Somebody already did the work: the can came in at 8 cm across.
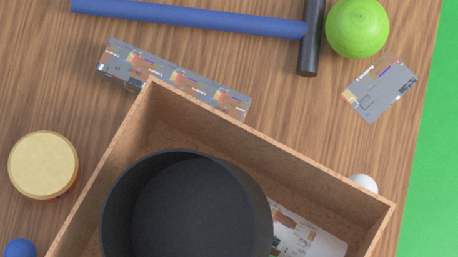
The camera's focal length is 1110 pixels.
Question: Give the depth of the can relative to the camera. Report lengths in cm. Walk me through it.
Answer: Actual size = 8.0 cm (from the question)
Edge pixels: (18, 140), (70, 192)
Size in pixels = √((70 - 18)² + (192 - 140)²) = 74 px
Depth = focal length × actual size / size in pixels = 1110 × 8.0 / 74 = 120.0 cm
